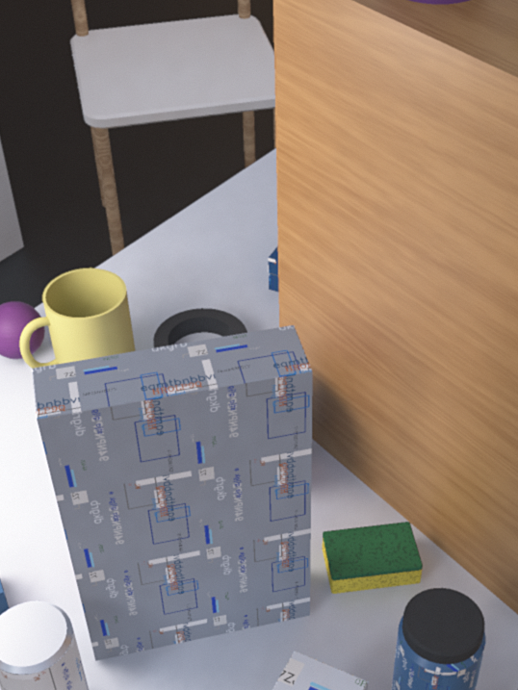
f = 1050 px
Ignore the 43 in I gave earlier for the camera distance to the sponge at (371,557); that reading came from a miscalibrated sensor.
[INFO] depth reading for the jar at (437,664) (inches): 31
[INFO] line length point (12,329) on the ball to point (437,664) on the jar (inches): 25
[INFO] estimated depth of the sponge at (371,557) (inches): 38
